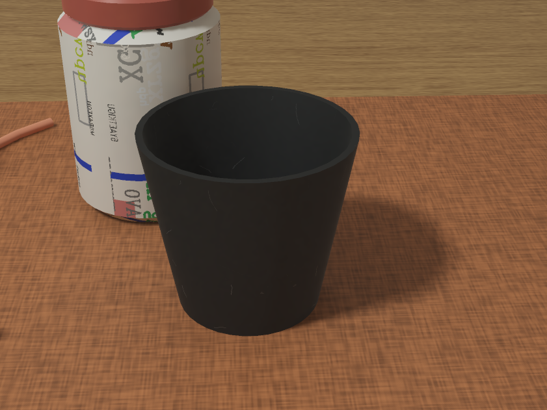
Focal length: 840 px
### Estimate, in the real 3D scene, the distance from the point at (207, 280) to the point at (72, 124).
about 134mm

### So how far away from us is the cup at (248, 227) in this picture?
about 317mm

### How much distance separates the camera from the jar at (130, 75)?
about 388mm

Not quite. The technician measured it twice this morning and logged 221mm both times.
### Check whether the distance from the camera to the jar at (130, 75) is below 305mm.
yep

